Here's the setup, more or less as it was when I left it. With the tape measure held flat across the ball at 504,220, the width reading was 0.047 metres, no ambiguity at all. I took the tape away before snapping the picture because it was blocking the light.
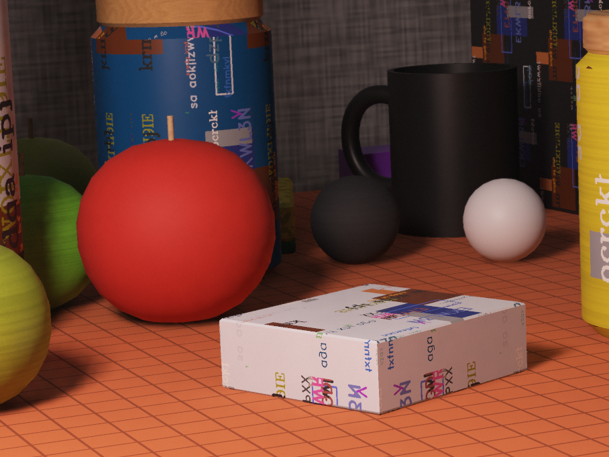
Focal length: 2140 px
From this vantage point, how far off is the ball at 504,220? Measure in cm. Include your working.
Physical span = 4.7 cm (from the question)
Opposite edges: (463, 220), (546, 220)
Span in pixels = 546 − 463 = 83 px
Depth = focal length × physical span ÷ span in pixels = 2140 × 4.7 ÷ 83 = 121.2 cm
